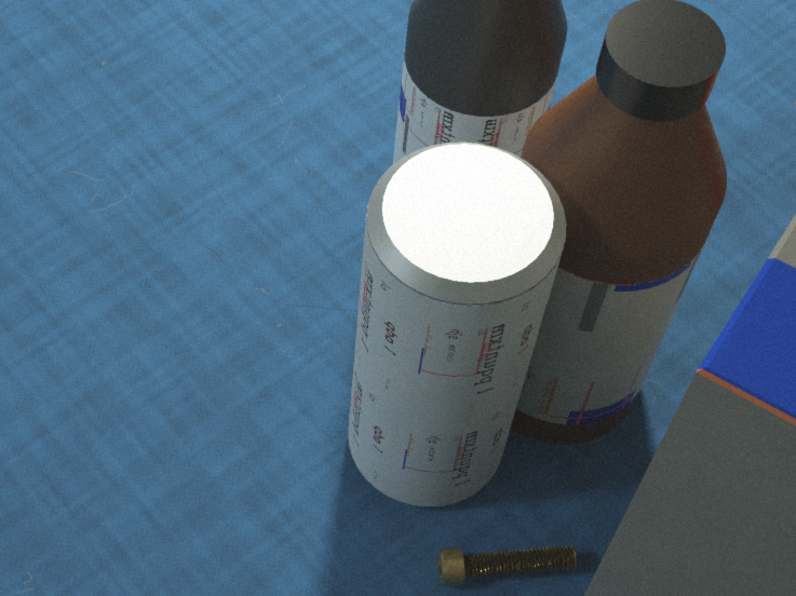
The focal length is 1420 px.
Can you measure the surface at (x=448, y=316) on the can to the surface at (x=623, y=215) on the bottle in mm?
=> 57 mm
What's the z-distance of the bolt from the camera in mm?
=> 459 mm
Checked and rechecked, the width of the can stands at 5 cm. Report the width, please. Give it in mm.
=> 50 mm
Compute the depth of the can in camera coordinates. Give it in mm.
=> 364 mm
